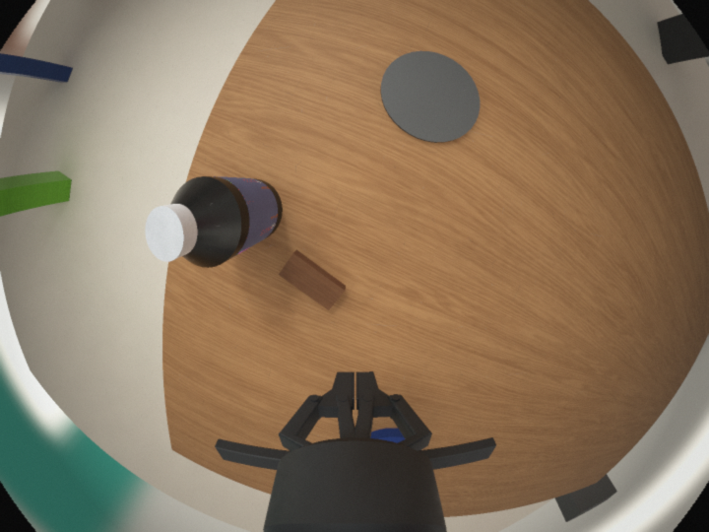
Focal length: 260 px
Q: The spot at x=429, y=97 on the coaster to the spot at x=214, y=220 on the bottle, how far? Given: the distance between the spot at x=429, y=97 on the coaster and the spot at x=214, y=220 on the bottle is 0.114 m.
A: 0.114 m
